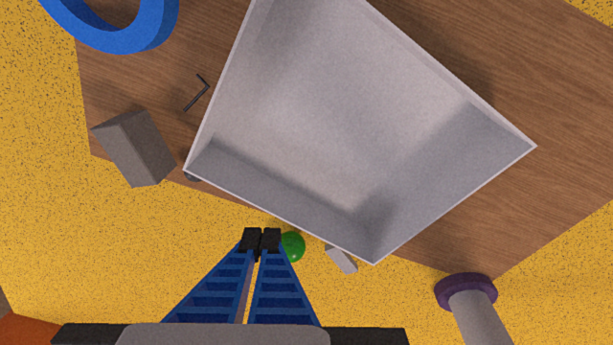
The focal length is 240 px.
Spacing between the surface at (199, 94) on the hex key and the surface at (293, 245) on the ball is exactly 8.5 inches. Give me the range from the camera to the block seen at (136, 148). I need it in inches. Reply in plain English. That's 9.7 inches.
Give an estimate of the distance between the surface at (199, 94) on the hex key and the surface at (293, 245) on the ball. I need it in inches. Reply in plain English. 8.5 inches
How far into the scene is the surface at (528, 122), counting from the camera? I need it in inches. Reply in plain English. The depth is 9.7 inches.
